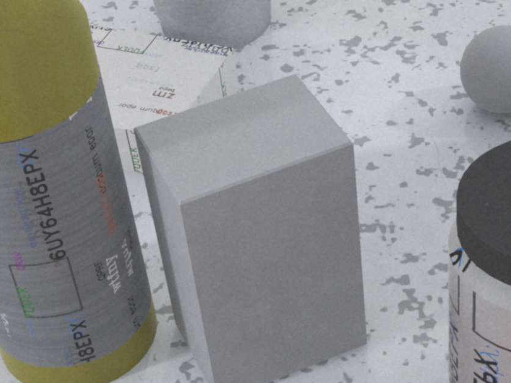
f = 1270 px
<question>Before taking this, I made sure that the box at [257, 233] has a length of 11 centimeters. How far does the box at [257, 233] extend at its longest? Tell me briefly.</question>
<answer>From what you told me, 11 centimeters.</answer>
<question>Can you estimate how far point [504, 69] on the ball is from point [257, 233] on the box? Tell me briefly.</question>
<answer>19 centimeters</answer>
